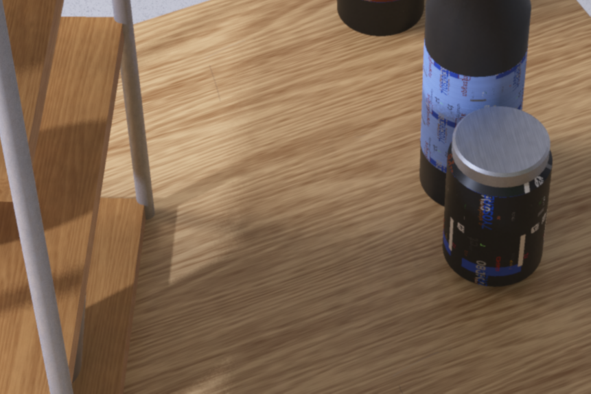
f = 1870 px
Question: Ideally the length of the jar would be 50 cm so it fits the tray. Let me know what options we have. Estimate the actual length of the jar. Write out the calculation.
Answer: Depth ≈ 138.5 cm
Edge pixels: (492, 286), (502, 107)
Apparent span = sqrt((502 - 492)^2 + (286 - 107)^2) = 179 px
True span = depth * apparent span / focal length = 138.5 * 179 / 1870 = 13.3 cm
